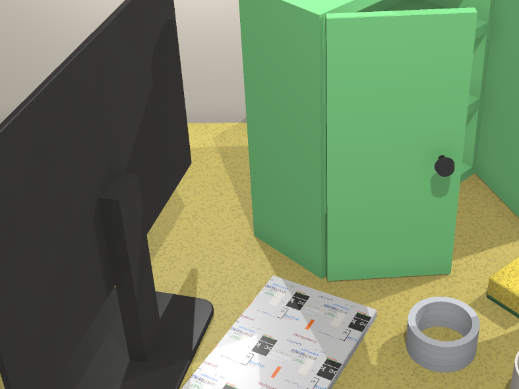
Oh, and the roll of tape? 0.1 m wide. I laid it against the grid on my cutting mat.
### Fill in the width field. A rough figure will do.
0.1 m.

